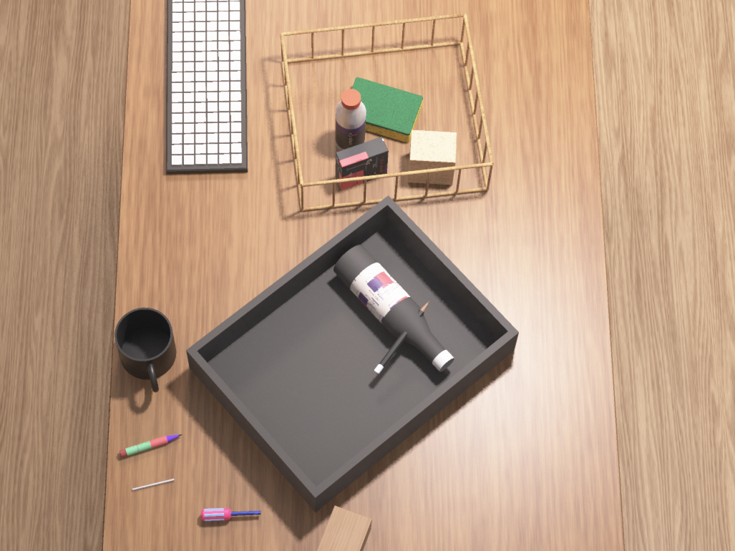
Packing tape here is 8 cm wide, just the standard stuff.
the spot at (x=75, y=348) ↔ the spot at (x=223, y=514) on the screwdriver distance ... 106 cm
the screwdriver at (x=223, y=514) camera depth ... 277 cm
